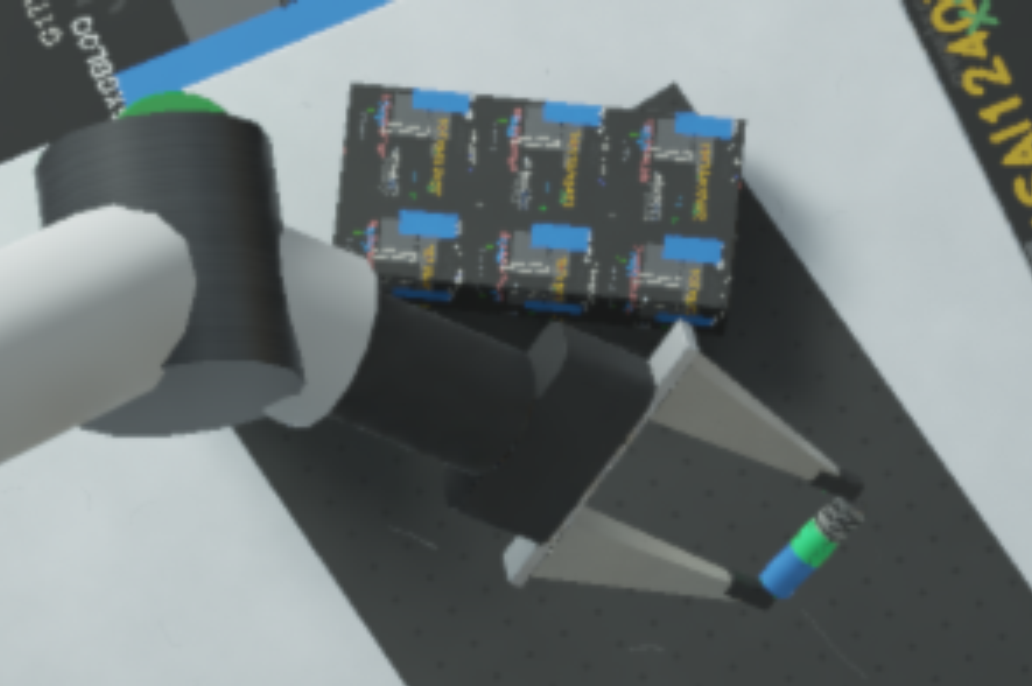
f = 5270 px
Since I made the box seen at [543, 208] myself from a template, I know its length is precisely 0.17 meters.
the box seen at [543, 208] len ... 0.17 meters
